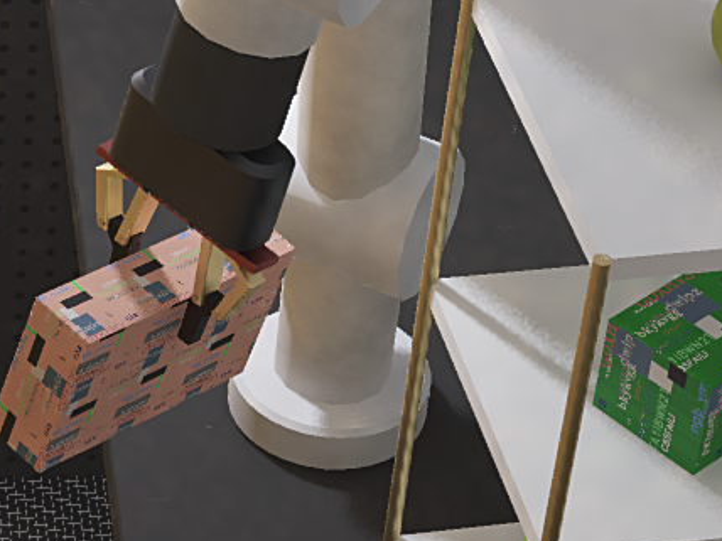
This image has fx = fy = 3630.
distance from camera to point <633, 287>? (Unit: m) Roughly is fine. About 2.1 m.
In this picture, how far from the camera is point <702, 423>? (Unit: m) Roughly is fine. About 2 m.
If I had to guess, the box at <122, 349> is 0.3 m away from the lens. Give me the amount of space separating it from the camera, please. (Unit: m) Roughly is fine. About 1.9 m.
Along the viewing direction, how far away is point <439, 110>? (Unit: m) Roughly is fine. About 2.6 m.
